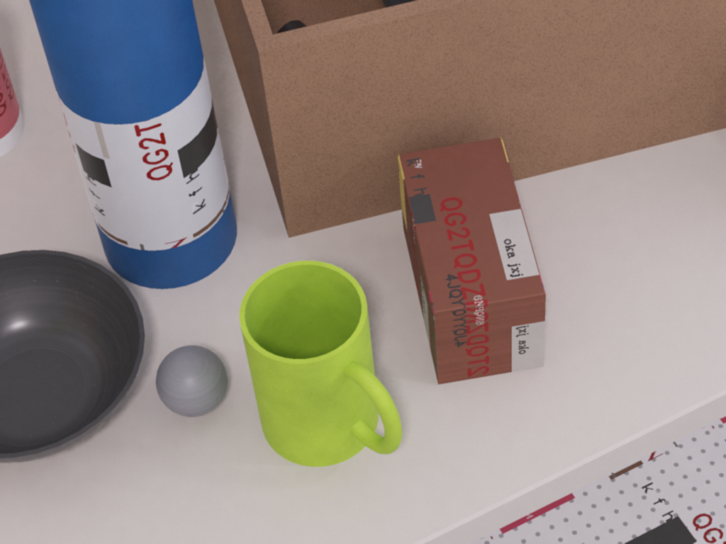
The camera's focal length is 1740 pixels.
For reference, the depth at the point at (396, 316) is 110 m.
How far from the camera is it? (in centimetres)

I think there's been a mix-up: it looks like 108.3 centimeters, not 110 m.

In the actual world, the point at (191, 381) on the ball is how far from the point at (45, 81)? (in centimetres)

31.8 centimeters.

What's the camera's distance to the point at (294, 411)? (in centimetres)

97.5 centimeters.

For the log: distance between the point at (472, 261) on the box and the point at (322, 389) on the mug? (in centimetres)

12.4 centimeters.

